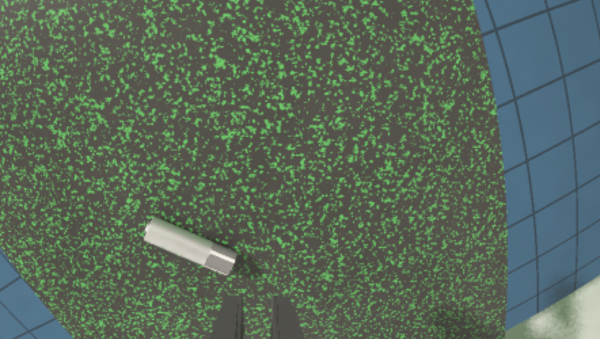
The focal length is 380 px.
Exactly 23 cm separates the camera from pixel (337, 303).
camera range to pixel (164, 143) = 18.2 cm
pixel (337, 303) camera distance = 23 cm
